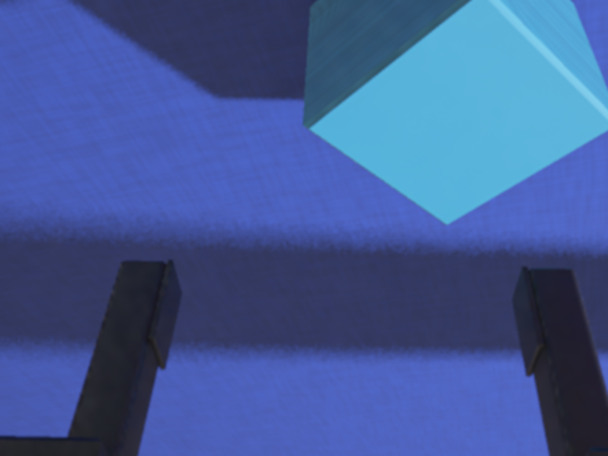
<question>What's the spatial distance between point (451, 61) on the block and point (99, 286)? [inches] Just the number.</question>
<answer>7</answer>
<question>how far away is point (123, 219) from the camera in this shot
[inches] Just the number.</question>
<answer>9</answer>
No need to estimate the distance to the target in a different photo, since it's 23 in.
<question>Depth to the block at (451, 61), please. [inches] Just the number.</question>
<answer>5</answer>
